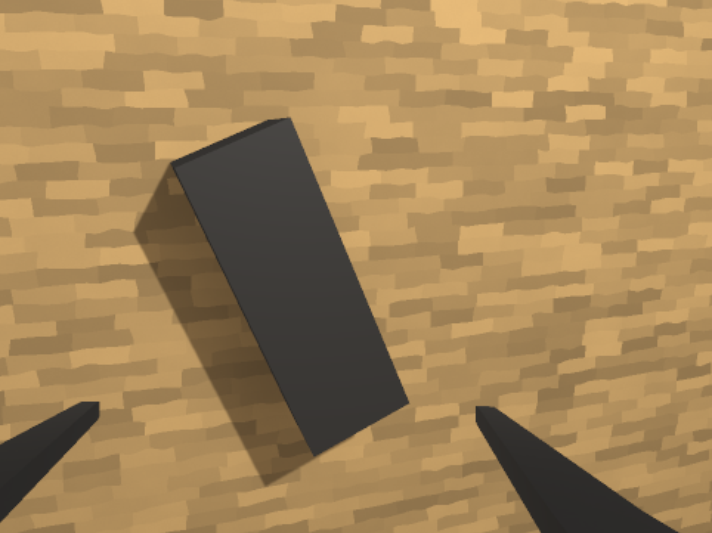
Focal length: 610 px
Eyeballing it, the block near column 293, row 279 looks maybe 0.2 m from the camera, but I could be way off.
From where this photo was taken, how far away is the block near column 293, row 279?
0.264 m

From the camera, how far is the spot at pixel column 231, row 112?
0.29 m

